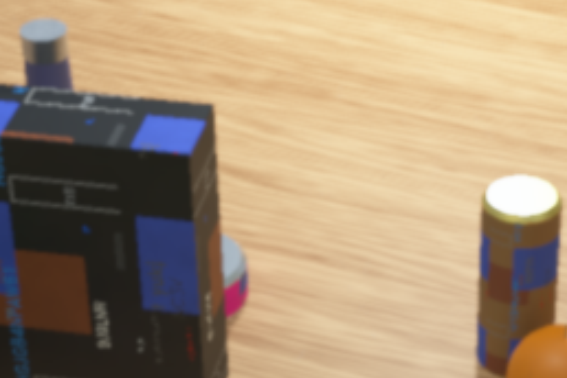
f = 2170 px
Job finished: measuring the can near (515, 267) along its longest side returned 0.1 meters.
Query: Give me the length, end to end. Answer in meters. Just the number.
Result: 0.1
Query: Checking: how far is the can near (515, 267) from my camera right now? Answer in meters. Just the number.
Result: 1.2
